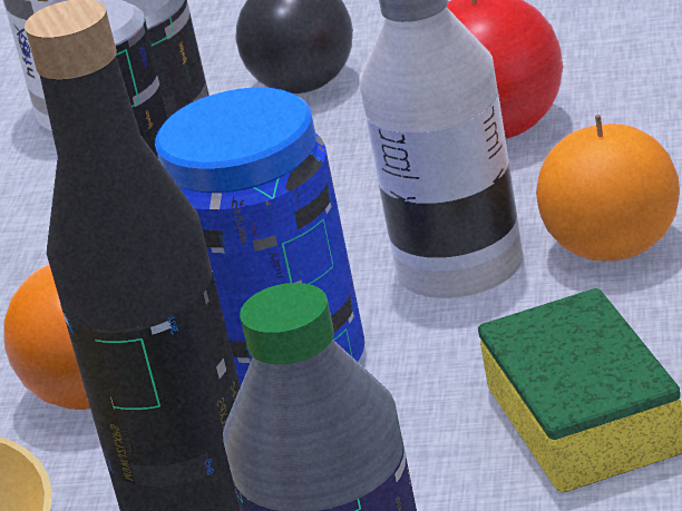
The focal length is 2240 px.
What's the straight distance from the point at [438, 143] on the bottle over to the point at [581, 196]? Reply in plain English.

Straight-line distance, the point at [438, 143] on the bottle to the point at [581, 196]: 6.9 centimeters.

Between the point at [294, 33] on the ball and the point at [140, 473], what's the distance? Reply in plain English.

From the point at [294, 33] on the ball to the point at [140, 473] it is 38 centimeters.

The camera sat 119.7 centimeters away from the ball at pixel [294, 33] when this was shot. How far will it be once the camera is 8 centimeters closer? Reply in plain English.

It works out to 111.7 centimeters.

